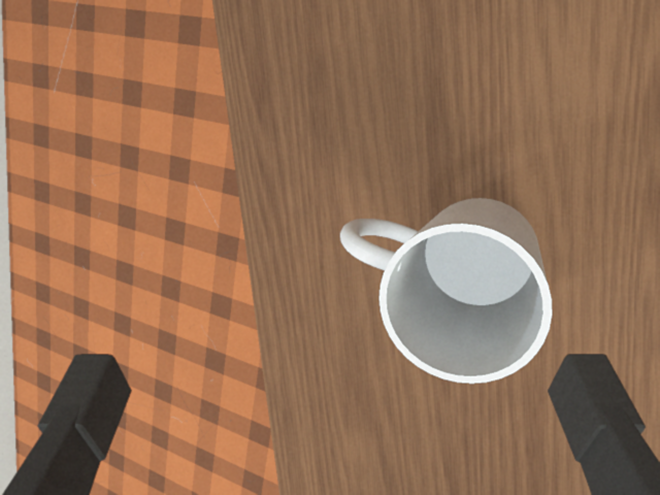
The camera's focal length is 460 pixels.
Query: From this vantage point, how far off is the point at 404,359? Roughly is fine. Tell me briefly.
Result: Looks like 32 cm.
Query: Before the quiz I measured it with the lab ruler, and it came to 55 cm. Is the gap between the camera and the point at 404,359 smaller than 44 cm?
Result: no
